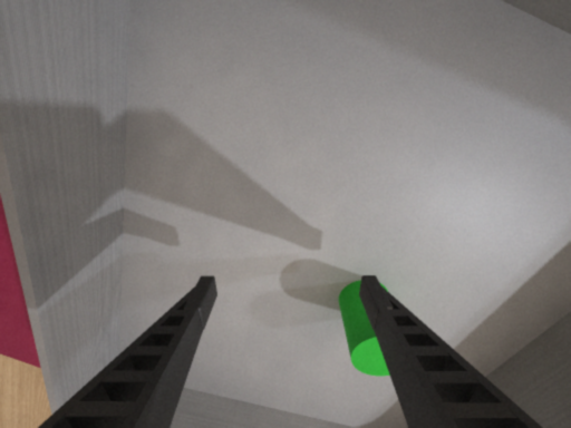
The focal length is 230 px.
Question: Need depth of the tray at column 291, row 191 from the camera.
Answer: Around 0.098 metres

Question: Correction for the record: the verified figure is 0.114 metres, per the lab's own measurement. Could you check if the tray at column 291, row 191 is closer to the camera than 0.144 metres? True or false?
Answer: True

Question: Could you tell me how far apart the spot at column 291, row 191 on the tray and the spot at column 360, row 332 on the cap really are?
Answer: Around 0.077 metres

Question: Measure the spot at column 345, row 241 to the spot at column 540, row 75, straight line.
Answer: Around 0.103 metres

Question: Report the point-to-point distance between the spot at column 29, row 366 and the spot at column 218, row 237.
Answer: Around 0.234 metres

